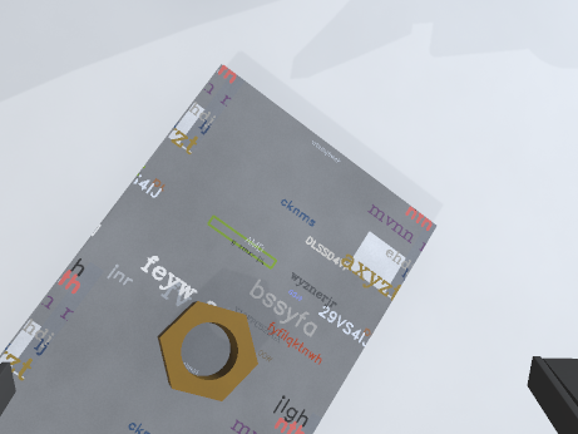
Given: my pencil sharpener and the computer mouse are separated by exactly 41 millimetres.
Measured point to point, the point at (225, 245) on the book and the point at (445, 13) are 196 millimetres apart.
